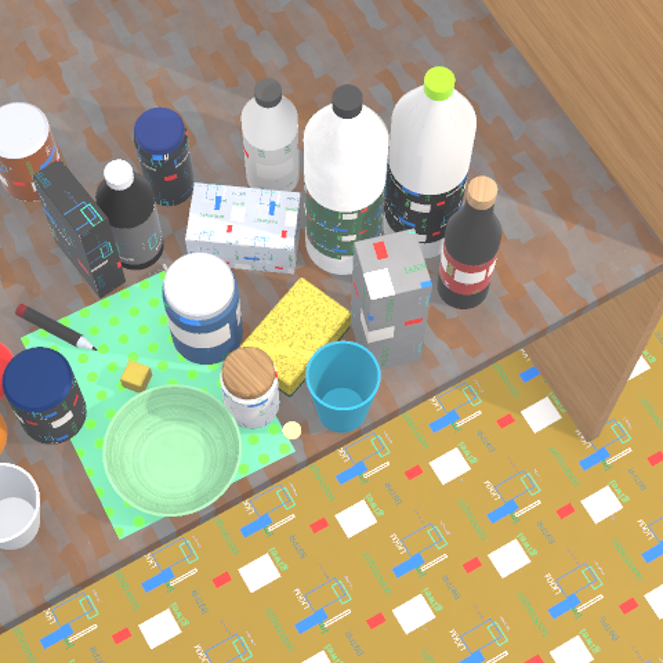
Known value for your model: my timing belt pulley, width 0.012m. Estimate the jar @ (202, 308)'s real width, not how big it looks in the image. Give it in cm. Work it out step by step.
Depth ≈ 157.4 cm
Edges: (166, 314), (238, 302)
Apparent size = sqrt((238 - 166)^2 + (314 - 302)^2) = 73 px
Focal length ≈ 1480 px
Physical size = depth * apparent size / focal length = 157.4 * 73 / 1480 = 7.8 cm
